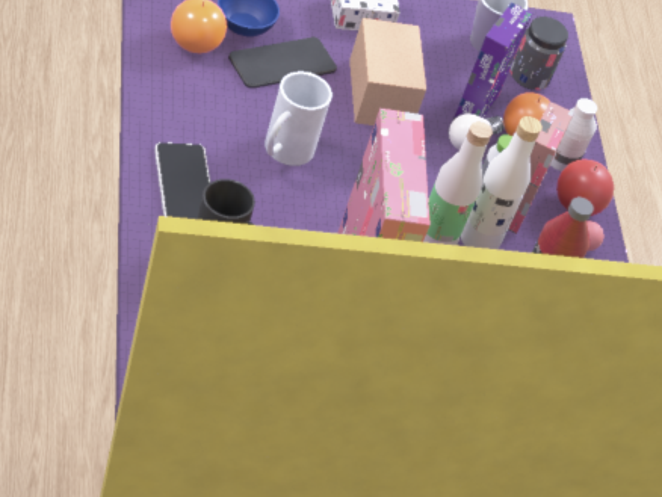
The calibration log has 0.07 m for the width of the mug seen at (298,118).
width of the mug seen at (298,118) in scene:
0.07 m.
